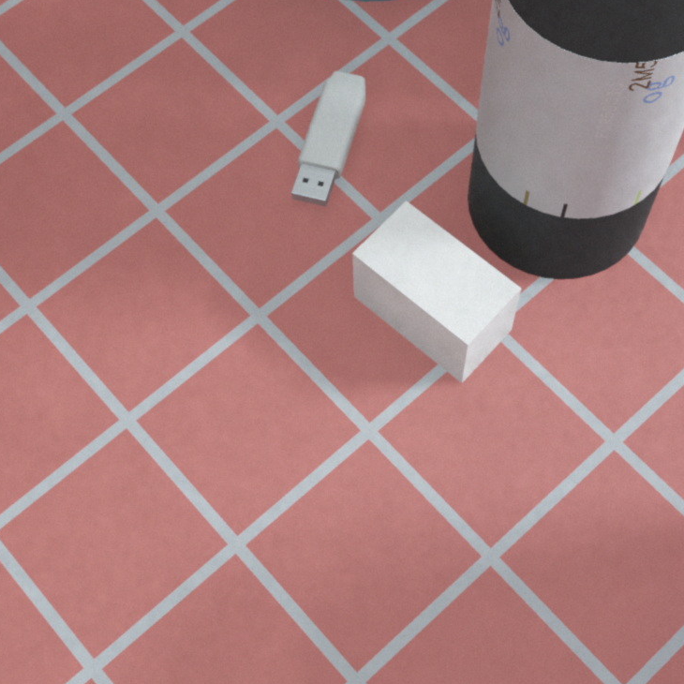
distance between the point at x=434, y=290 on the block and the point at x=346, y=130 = 79 mm
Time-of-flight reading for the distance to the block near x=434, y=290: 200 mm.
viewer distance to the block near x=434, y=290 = 200 mm
